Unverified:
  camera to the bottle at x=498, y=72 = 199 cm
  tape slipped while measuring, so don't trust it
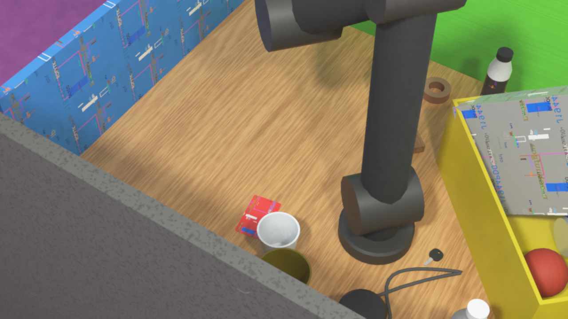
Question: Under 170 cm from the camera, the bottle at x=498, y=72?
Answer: yes

